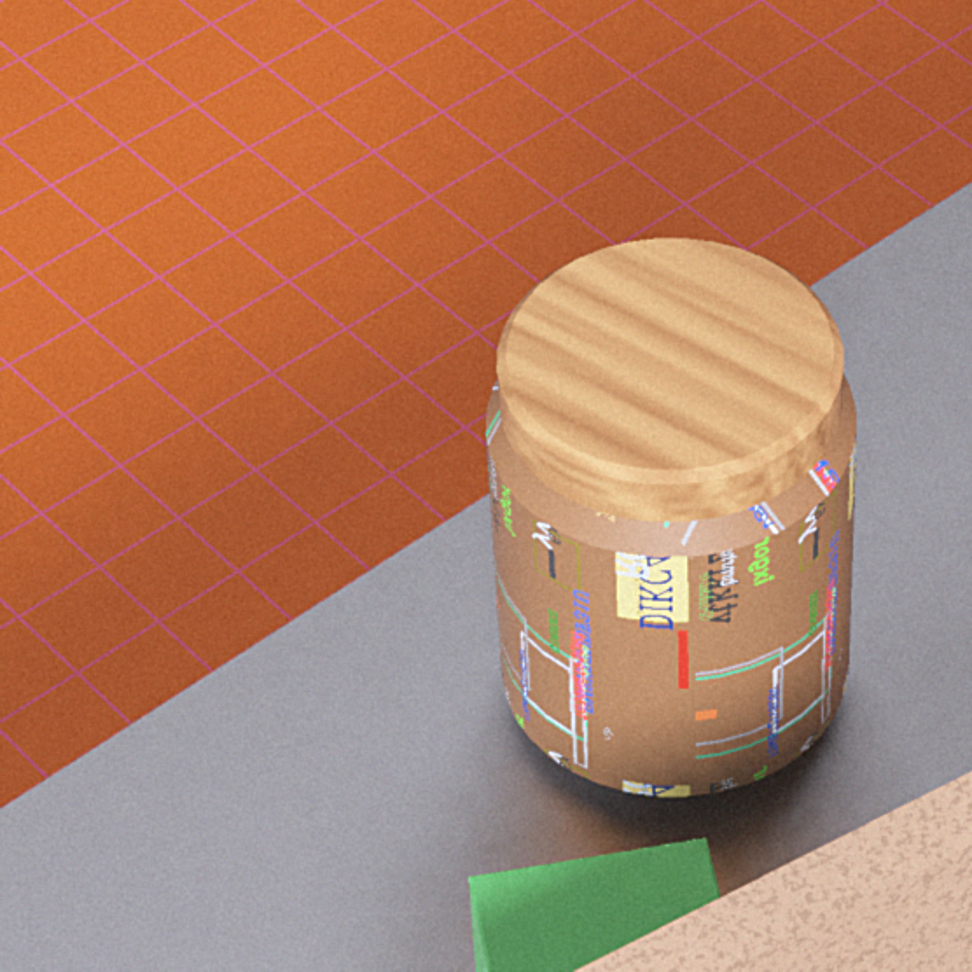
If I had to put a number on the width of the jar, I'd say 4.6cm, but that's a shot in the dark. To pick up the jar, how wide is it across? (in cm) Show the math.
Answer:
Distance from the camera ≈ 82.2 cm
Opposite edges: (492, 516), (853, 516)
Size in the image = 853 − 492 = 361 px
Focal length ≈ 4000 px
True size = distance from the camera × size in the image ÷ focal length = 82.2 × 361 ÷ 4000 = 7.4 cm
